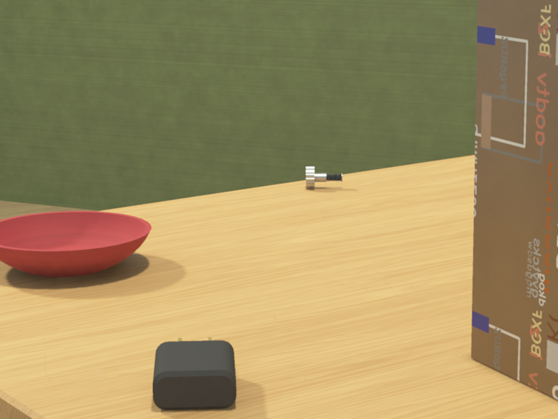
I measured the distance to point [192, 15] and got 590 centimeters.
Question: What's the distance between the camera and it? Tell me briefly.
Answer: That's given as 590 centimeters.

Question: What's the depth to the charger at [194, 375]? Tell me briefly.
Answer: It's 73 centimeters away.

